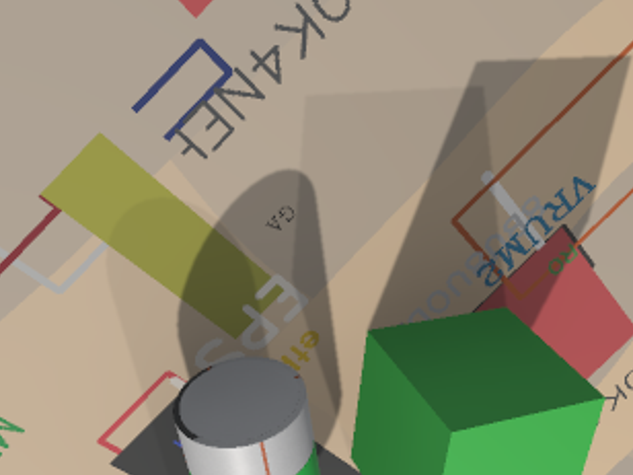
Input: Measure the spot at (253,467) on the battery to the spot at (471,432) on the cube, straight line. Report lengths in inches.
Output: around 2.1 inches
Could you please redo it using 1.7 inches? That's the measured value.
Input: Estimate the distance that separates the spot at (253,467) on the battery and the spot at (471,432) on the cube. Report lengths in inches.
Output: 1.7 inches
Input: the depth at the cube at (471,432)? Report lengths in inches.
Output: around 6.8 inches
